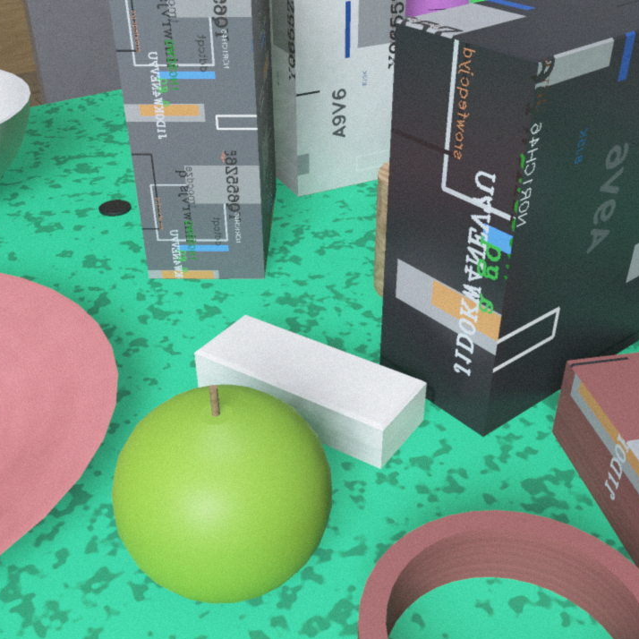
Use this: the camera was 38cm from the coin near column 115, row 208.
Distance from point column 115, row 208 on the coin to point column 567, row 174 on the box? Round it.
23cm
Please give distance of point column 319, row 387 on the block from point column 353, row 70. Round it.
18cm
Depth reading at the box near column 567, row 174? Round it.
22cm
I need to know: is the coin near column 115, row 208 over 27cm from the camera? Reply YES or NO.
YES
